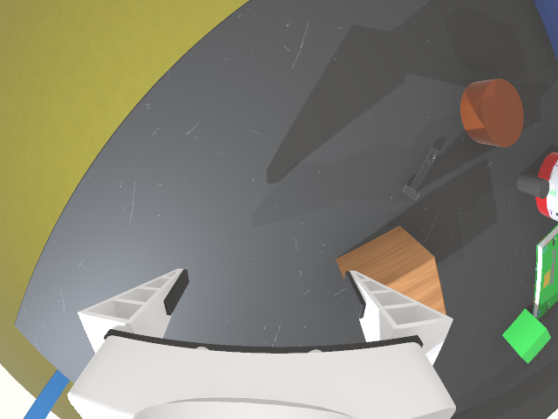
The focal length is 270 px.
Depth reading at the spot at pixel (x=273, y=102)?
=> 15 cm
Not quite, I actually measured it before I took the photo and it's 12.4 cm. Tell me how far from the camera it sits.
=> 12.4 cm
